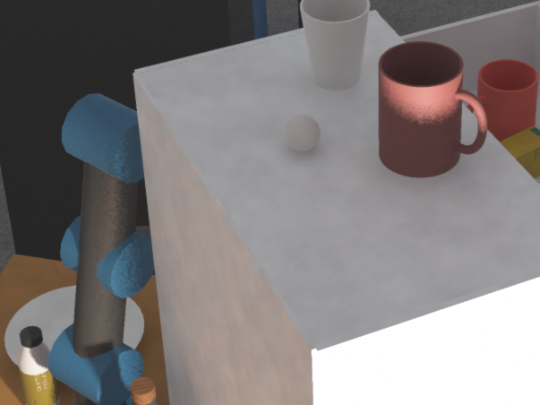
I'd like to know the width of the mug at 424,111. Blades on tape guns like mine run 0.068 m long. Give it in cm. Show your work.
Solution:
Distance from the camera ≈ 157.2 cm
Edges: (379, 109), (484, 109)
Span in pixels = 484 - 379 = 105 px
Focal length ≈ 1520 px
Real span = distance from the camera · span in pixels / focal length = 157.2 · 105 / 1520 = 10.9 cm
